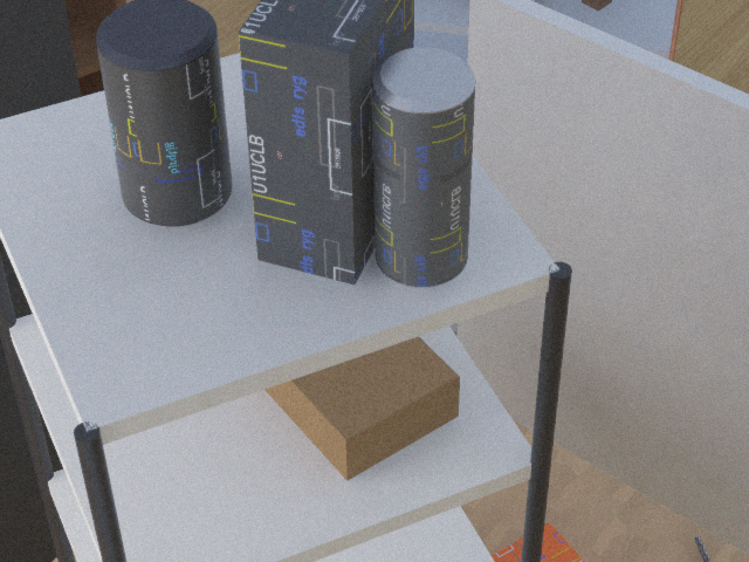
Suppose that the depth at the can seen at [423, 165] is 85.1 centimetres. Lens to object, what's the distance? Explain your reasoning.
Depth ≈ 85.1 cm (as stated)
Answer: 85.1 cm
